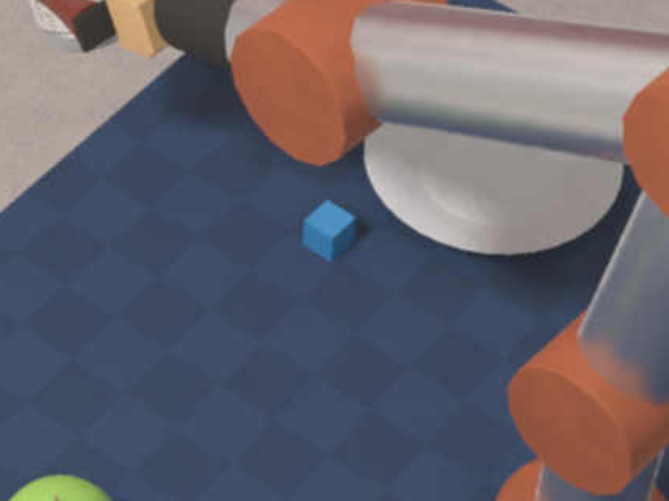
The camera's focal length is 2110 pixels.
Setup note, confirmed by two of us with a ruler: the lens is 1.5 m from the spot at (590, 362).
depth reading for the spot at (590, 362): 1.5 m
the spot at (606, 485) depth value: 1.5 m
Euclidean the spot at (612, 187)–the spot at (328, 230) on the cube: 0.3 m
